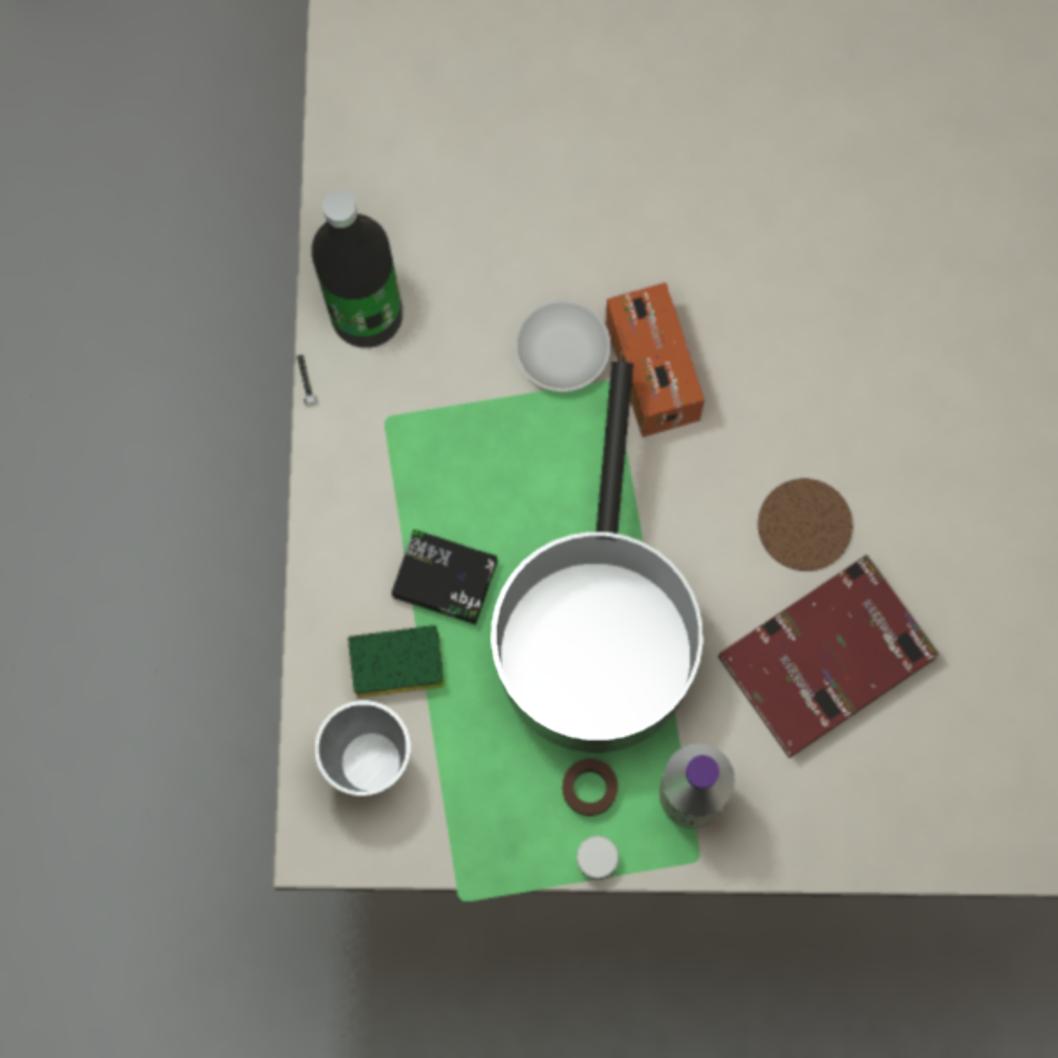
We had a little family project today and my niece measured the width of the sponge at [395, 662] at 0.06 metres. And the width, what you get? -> 0.06 metres
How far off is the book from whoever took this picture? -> 2.22 metres
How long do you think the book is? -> 0.18 metres
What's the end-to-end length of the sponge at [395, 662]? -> 0.09 metres
